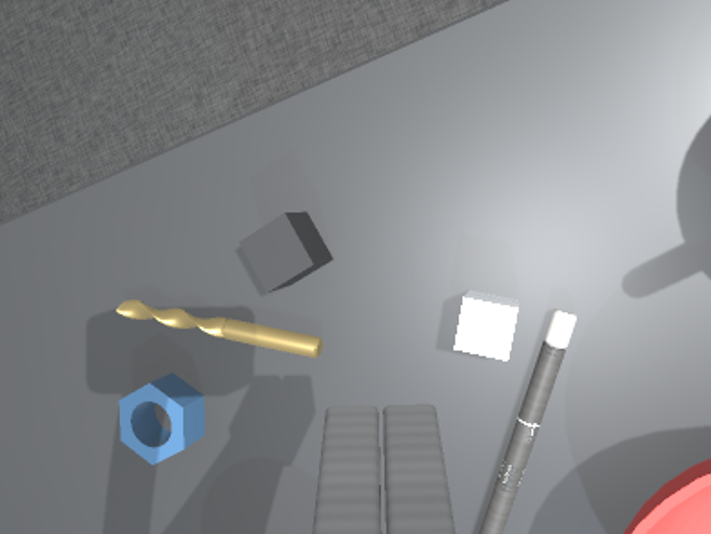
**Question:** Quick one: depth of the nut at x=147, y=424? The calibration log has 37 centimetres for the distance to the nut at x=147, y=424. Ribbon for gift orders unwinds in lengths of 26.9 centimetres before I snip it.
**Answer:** 37 centimetres

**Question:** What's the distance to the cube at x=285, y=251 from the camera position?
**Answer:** 30.8 centimetres

